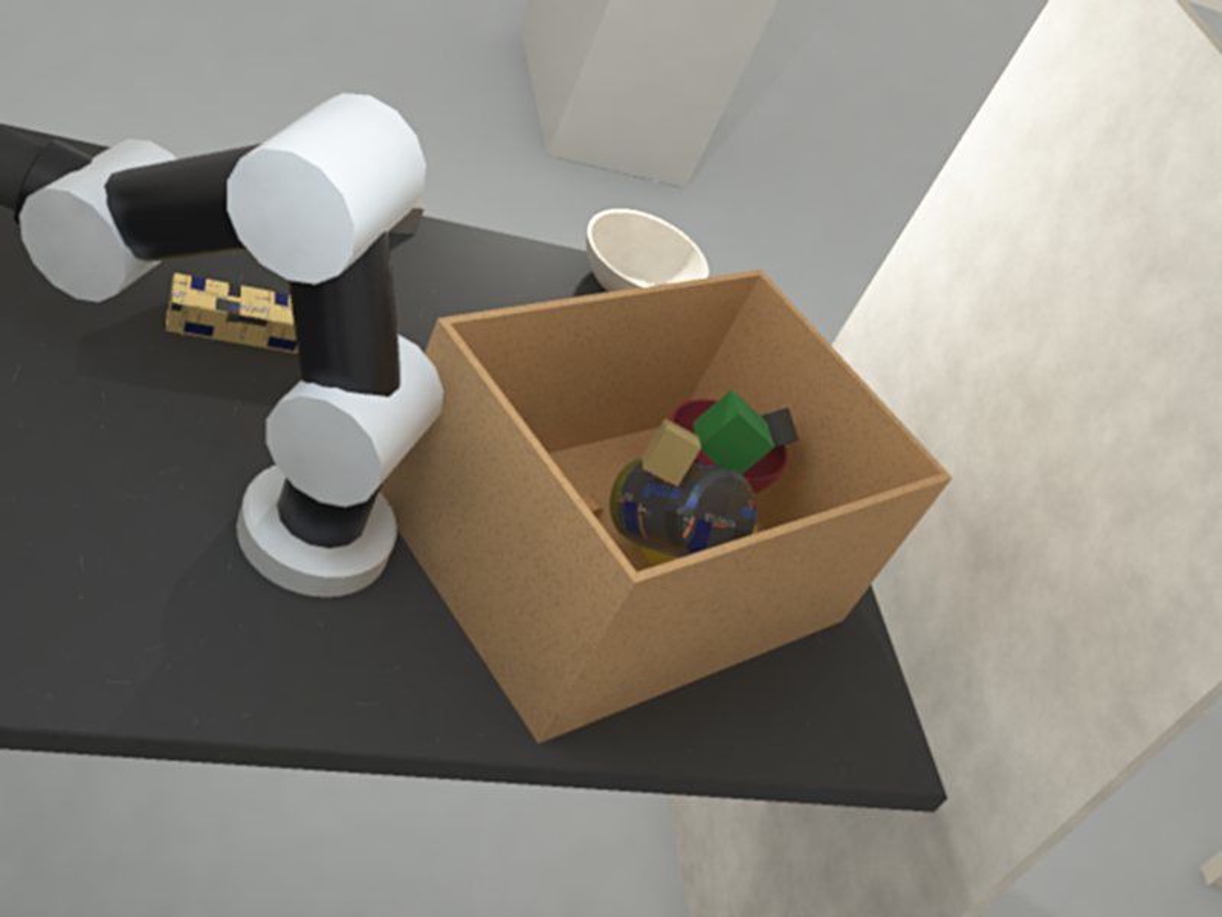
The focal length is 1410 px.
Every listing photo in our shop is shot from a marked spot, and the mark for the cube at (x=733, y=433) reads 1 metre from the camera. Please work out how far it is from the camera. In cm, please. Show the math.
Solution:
Depth ≈ 100.0 cm, as given
So the depth is 100.0 cm.
